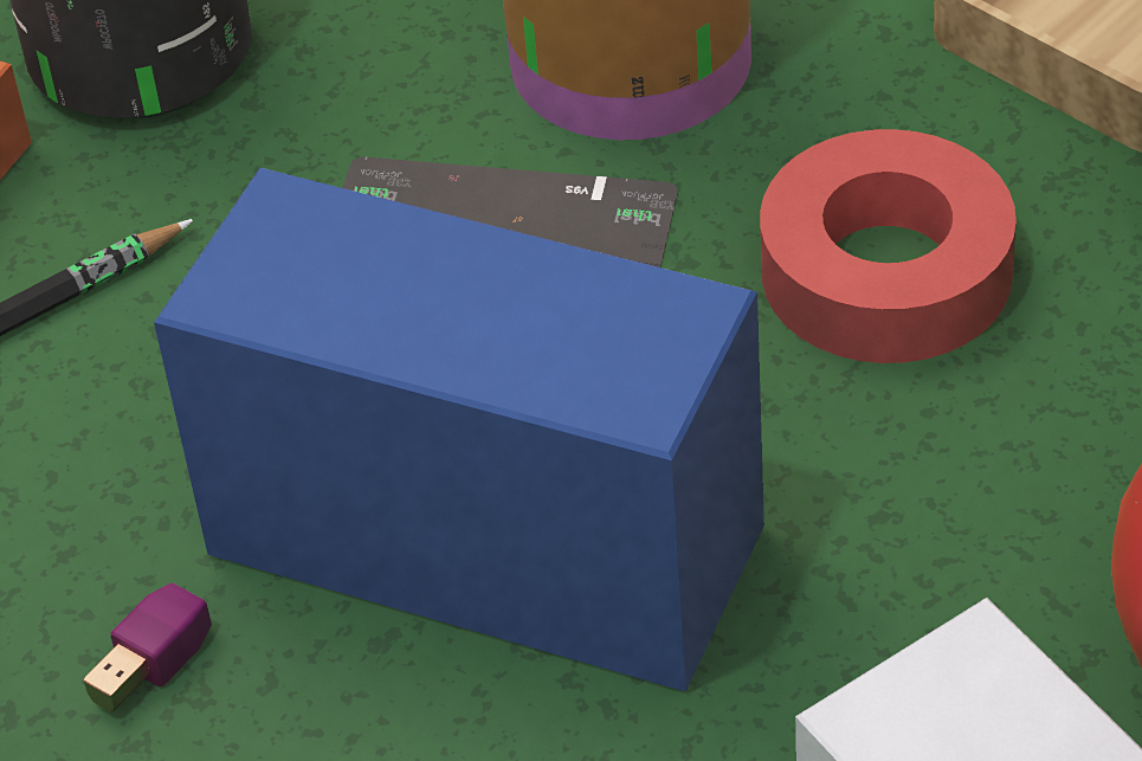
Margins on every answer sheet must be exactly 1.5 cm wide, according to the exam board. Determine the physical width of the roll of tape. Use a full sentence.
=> The roll of tape has a width of 6.1 cm.
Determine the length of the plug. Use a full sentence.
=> The overall length of the plug works out to 3.2 cm.
